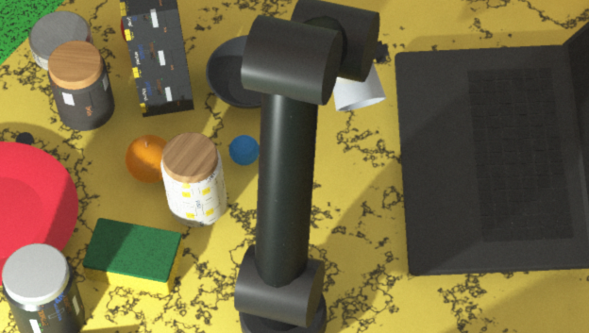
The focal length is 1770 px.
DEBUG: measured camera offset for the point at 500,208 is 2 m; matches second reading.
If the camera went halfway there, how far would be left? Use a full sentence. Going by the figure you gave, it's 1 m.
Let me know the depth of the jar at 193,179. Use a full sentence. The jar at 193,179 has a depth from the camera of 1.93 m.
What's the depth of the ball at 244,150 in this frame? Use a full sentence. The ball at 244,150 sits 2.03 m from the camera.
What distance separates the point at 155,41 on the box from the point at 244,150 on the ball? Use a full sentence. In the real scene, the point at 155,41 on the box and the point at 244,150 on the ball are separated by 0.16 m, point to point.
